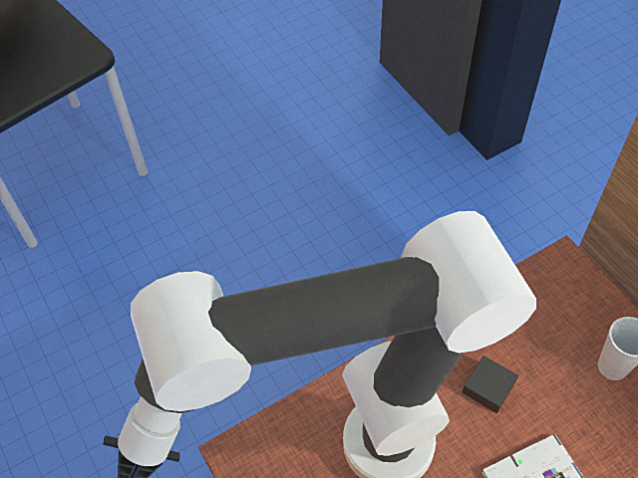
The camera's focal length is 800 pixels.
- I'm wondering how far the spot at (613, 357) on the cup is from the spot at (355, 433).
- ~40.9 centimetres
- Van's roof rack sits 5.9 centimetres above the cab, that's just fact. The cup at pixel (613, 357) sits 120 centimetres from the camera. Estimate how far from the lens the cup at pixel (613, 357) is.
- 120 centimetres
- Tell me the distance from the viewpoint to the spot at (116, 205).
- ~230.9 centimetres
